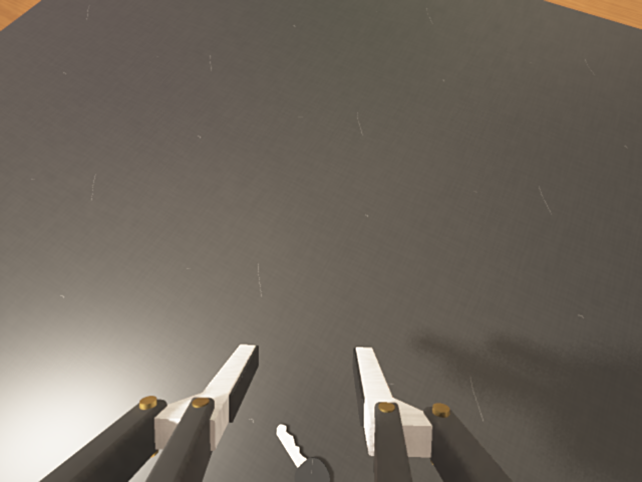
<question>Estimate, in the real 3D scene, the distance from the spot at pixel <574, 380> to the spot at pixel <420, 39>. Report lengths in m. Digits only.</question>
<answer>0.351</answer>
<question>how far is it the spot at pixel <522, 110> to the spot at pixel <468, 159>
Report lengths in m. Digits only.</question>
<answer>0.082</answer>
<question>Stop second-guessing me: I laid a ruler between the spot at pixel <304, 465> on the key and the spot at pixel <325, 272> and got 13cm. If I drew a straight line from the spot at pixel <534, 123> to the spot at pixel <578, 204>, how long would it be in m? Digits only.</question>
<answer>0.09</answer>
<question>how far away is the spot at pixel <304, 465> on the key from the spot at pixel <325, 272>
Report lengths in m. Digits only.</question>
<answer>0.13</answer>
